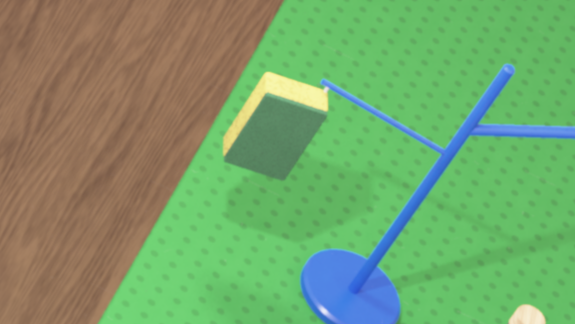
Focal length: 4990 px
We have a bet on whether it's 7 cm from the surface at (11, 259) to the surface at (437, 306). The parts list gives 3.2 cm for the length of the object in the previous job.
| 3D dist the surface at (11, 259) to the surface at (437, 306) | 121 cm |
